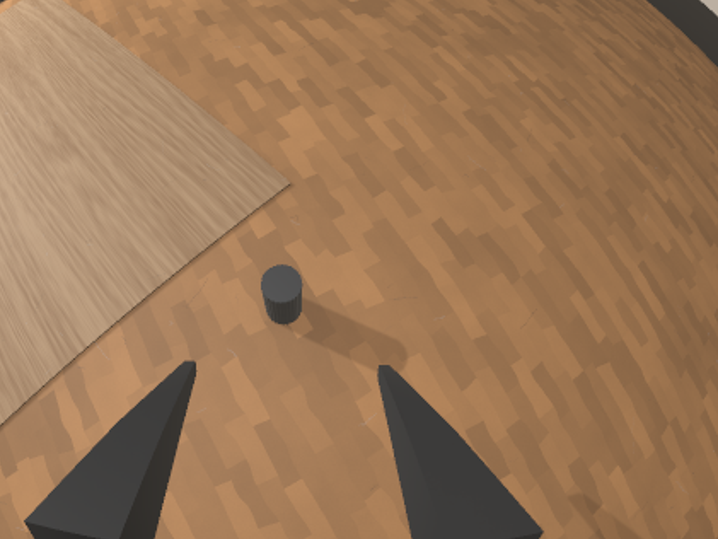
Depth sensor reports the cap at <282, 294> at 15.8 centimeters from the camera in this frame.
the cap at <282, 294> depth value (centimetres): 15.8
